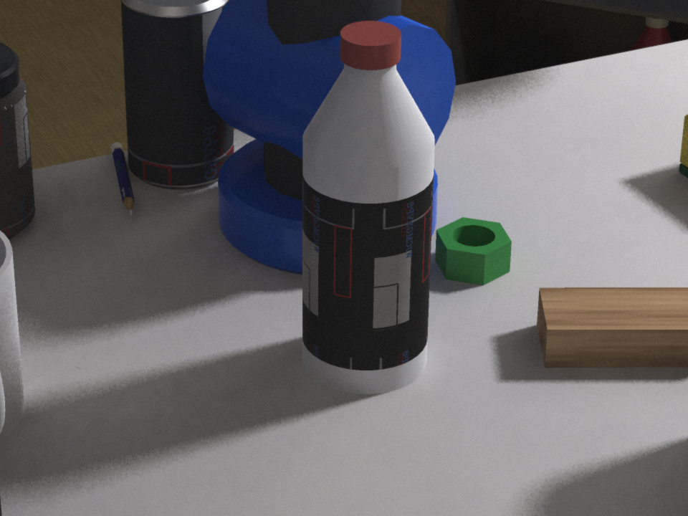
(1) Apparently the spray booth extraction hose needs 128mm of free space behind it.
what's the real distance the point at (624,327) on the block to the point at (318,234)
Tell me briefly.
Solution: Close to 177mm.
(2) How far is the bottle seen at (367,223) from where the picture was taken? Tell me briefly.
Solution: Maybe 1051mm.
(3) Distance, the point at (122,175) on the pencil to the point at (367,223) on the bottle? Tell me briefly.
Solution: About 286mm, straight-line.
